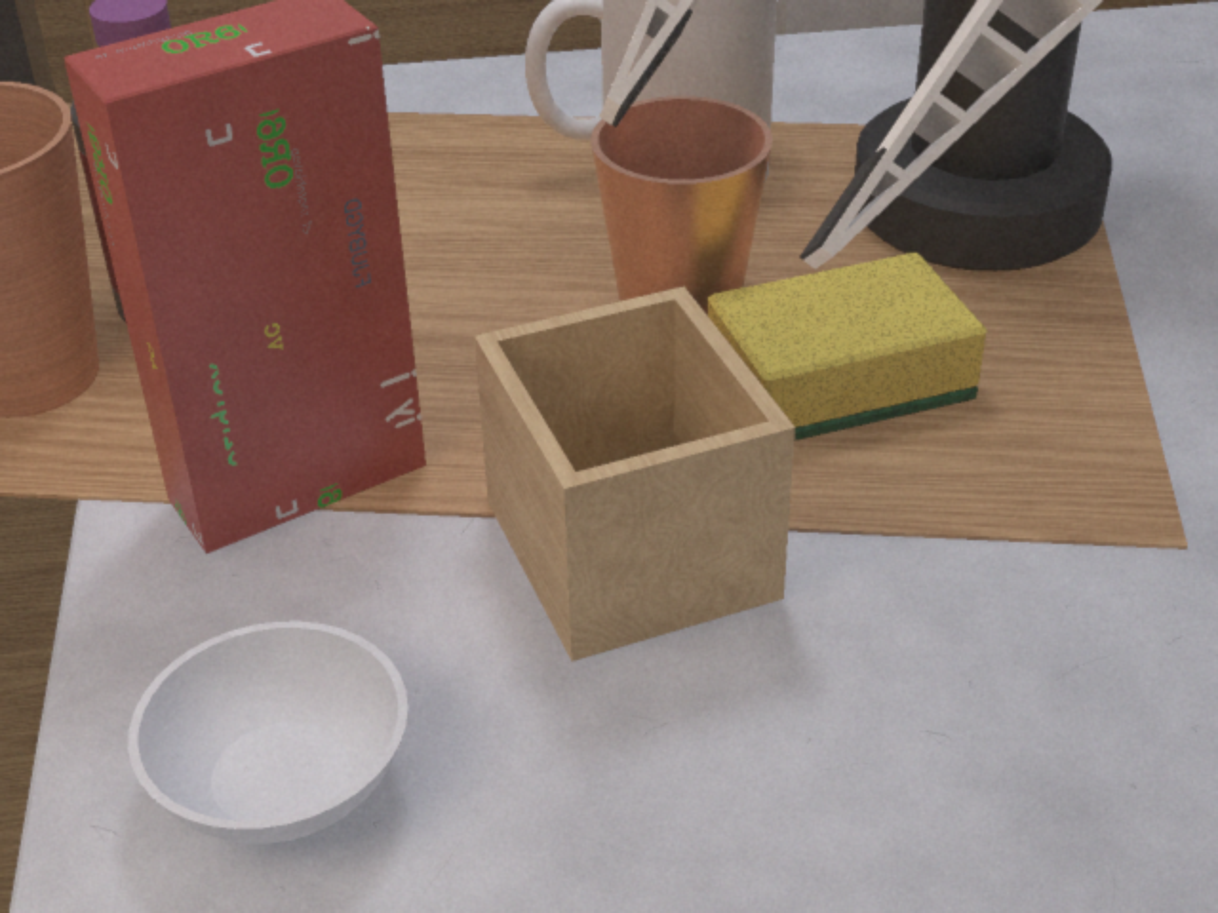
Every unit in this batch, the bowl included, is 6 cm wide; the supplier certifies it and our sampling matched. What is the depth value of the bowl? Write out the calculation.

Physical size: about 6.0 cm, as given
Endpoints: (130, 733), (402, 733)
Apparent size = 402 - 130 = 272 px
Focal length: about 1710 px
Distance = focal length * physical size / apparent size = 1710 * 6.0 / 272 = 37.7 cm
